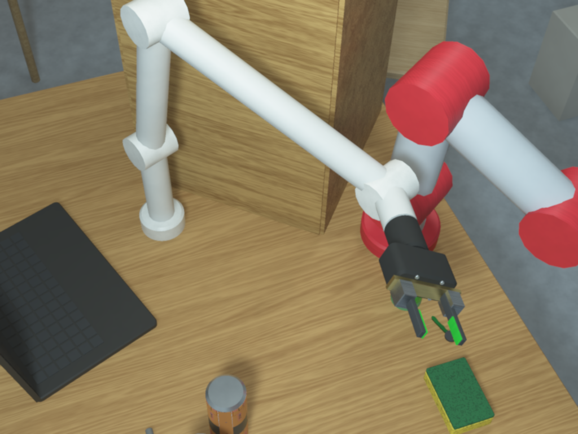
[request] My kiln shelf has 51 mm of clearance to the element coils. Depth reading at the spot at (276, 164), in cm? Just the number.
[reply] 128.9
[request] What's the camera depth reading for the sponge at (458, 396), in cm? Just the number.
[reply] 117.9
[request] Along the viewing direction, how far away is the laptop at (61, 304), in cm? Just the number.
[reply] 127.8
